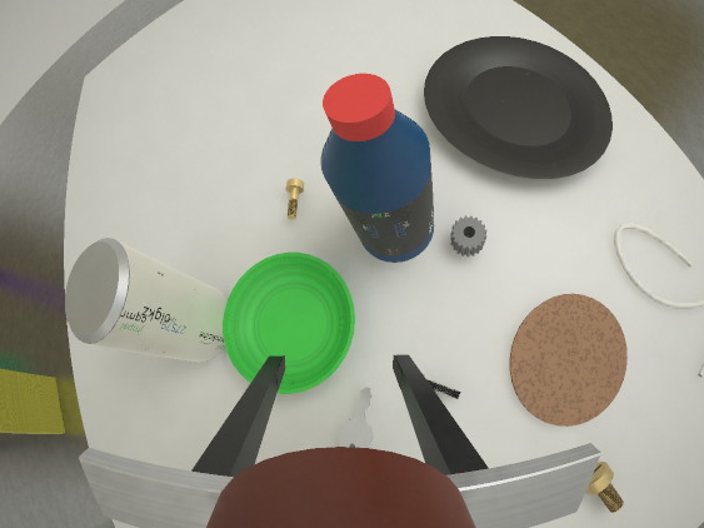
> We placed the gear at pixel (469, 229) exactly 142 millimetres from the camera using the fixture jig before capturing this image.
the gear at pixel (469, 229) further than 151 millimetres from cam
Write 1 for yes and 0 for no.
0
